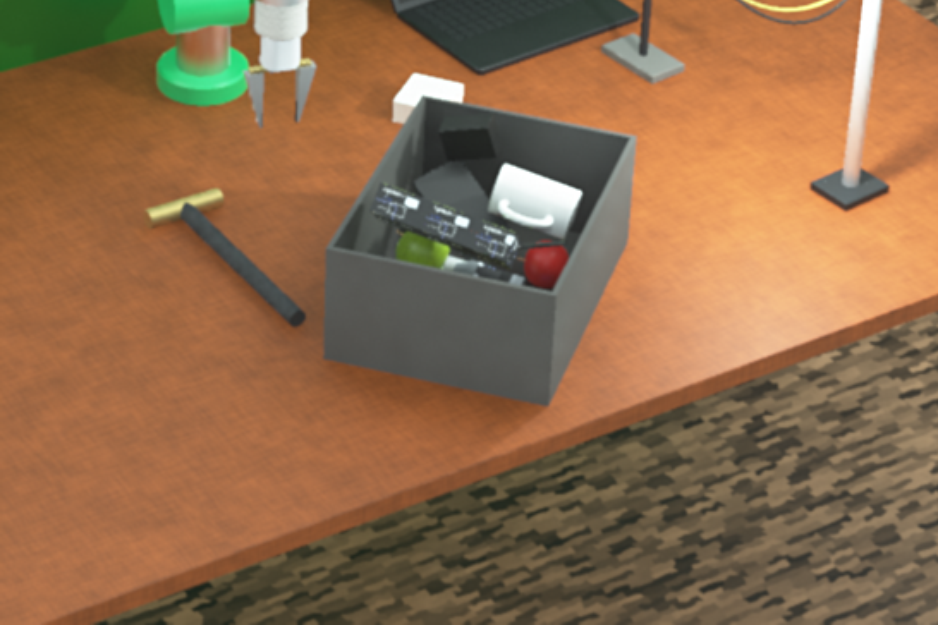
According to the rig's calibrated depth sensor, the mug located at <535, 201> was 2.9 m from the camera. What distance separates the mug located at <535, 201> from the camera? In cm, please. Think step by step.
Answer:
Depth = 290.0 cm (your figure)
There's nothing to calculate: the depth is 290.0 cm.
